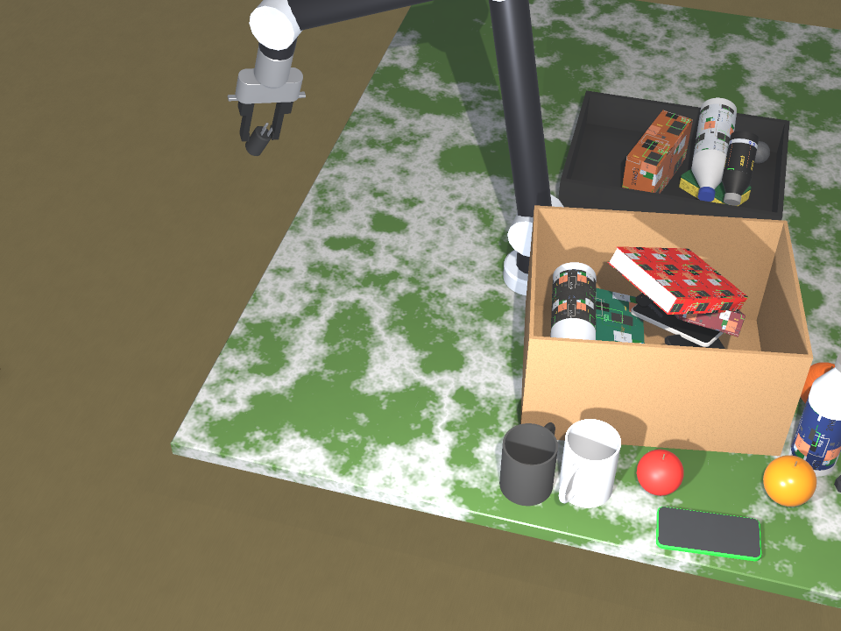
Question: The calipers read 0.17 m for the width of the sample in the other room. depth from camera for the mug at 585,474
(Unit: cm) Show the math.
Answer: True span ≈ 7.7 cm
Edge pixels: (563, 458), (616, 468)
Apparent span = √((616 − 563)² + (468 − 458)²) = 54 px
Focal length ≈ 1210 px
Depth = focal length × true span / apparent span = 1210 × 7.7 / 54 = 172.5 cm
